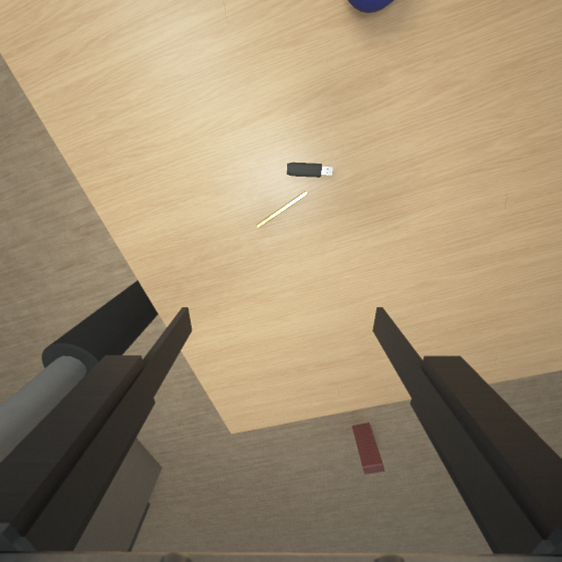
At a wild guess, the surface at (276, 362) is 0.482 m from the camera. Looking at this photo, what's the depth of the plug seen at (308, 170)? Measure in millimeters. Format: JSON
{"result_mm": 263}
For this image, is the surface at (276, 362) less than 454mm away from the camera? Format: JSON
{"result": true}
